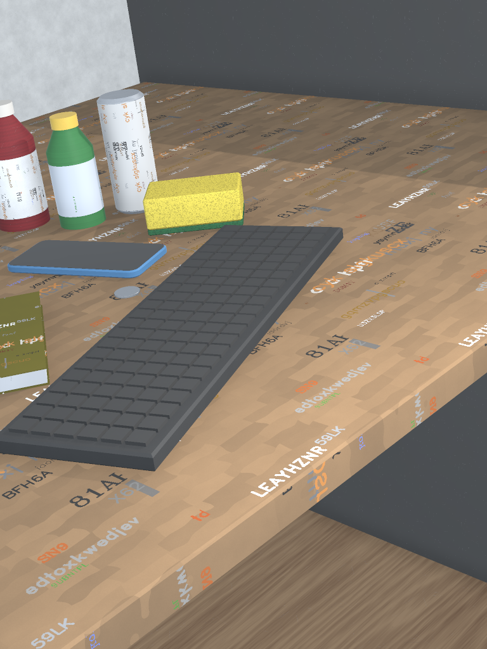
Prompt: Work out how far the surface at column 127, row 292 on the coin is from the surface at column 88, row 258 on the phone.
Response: 4 in.

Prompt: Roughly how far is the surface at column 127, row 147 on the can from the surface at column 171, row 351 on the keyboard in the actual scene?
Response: 16 in.

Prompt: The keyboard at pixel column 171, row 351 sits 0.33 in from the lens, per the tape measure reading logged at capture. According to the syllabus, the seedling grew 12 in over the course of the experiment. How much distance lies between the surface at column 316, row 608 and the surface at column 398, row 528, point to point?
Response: 9 in.

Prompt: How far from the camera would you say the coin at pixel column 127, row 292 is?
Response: 40 in.

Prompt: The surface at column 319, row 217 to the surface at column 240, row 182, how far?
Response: 4 in.

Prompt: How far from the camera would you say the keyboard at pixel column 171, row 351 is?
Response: It looks closer to 34 in, so I'd double-check that 0.33 in.

